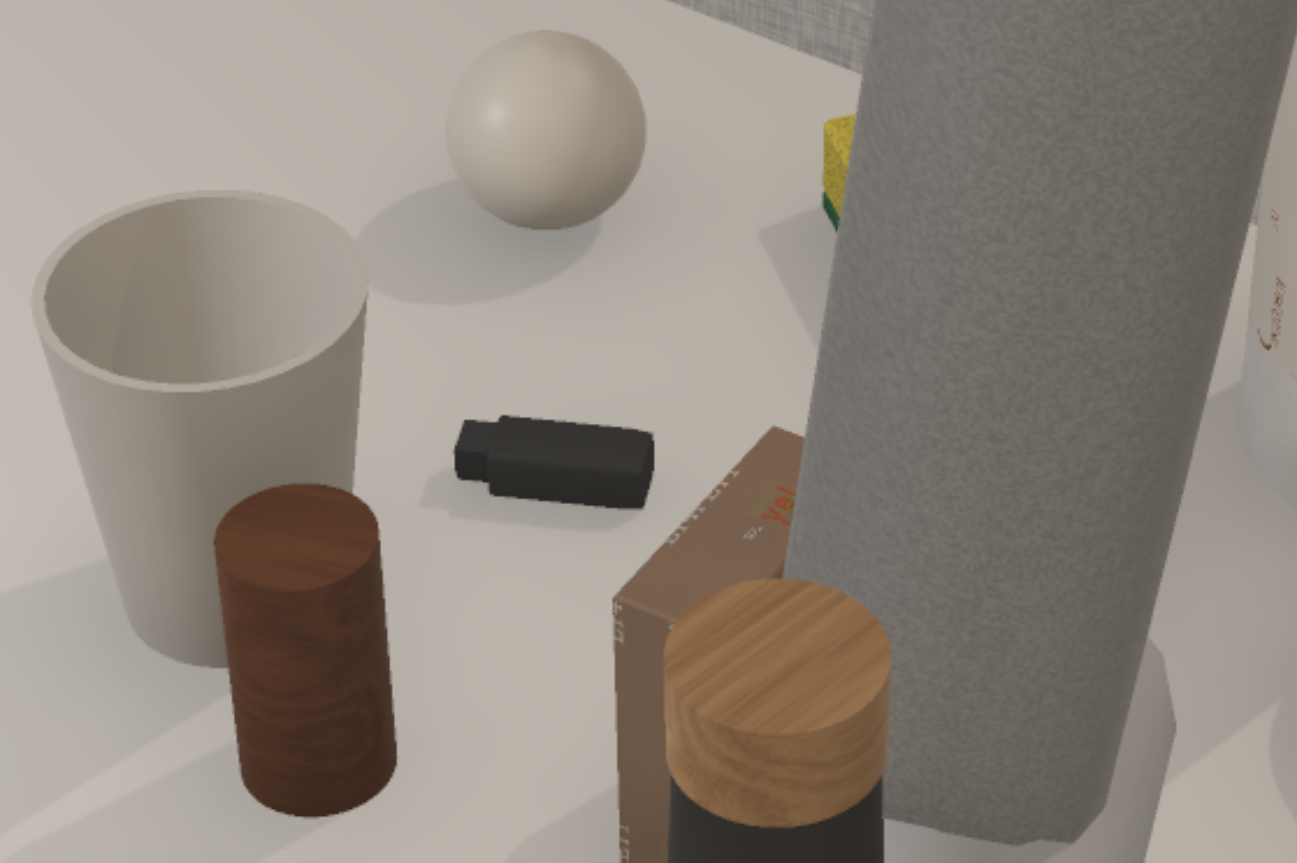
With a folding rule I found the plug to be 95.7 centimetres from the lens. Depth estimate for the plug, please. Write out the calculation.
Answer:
Distance = 95.7 cm (your figure)
Answer: 95.7 cm
